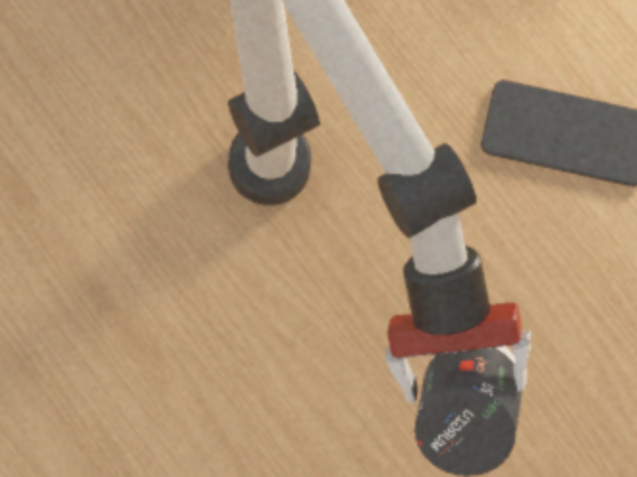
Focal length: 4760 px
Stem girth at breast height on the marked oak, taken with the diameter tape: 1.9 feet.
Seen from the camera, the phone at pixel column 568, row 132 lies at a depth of 15.1 feet.
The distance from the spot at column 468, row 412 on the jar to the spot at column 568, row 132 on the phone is 1.7 feet.
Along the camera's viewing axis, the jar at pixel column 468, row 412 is 13.7 feet out.
